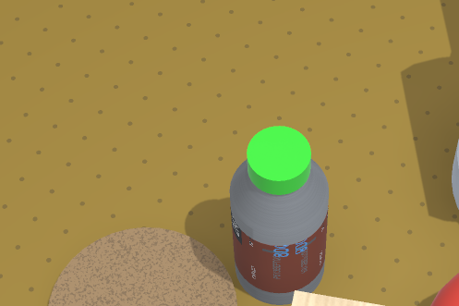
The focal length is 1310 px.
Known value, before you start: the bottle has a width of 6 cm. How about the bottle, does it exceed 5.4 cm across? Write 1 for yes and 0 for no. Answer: 1
